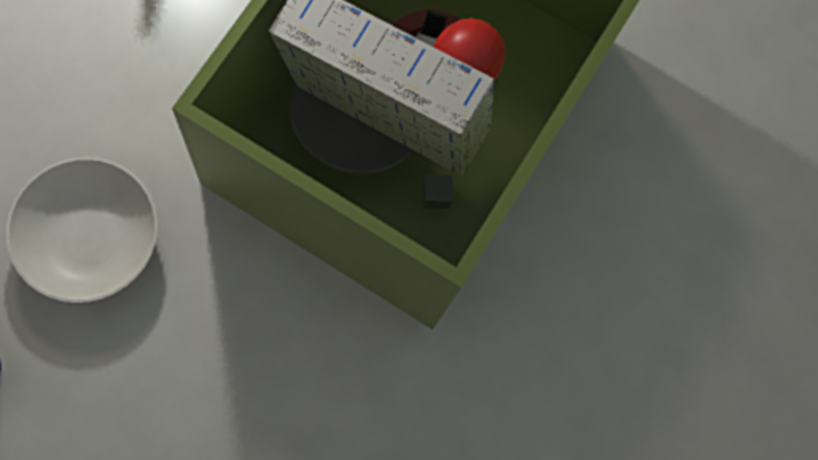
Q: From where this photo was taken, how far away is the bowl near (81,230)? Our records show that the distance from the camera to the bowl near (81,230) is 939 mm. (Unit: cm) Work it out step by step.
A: Distance from the camera = 93.9 cm (from the question)
Answer: 93.9 cm
